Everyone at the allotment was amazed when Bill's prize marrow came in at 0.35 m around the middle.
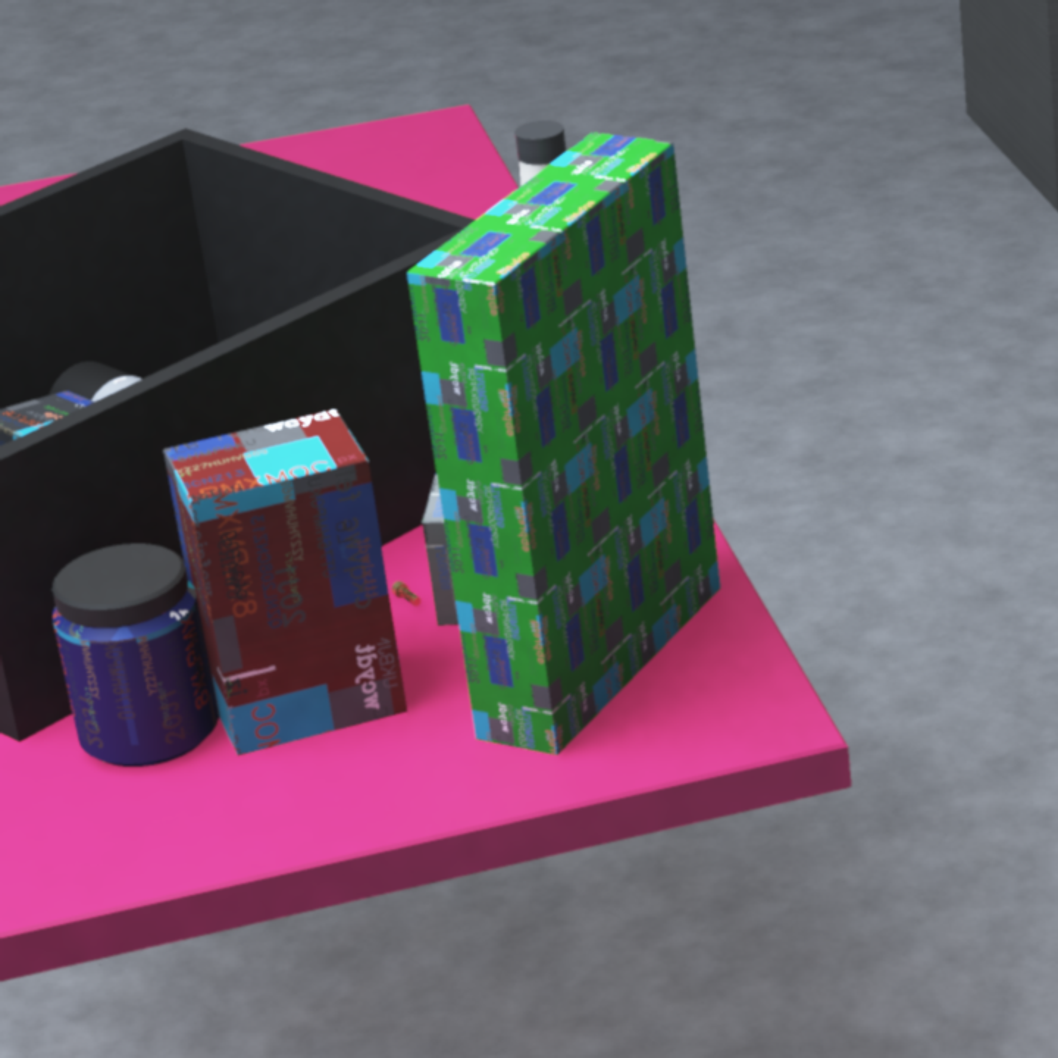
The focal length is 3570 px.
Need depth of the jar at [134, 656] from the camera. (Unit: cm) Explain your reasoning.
Actual size ≈ 12.3 cm
Edge pixels: (112, 547), (156, 764)
Apparent size = √((156 - 112)² + (764 - 547)²) = 221 px
Distance = focal length × actual size / apparent size = 3570 × 12.3 / 221 = 198.7 cm
